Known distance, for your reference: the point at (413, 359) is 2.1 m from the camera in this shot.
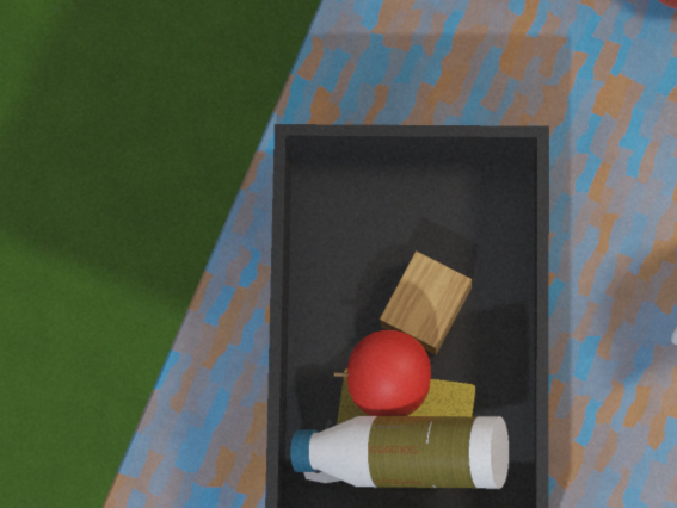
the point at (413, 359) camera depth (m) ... 2.1
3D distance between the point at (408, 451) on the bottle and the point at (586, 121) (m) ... 0.4
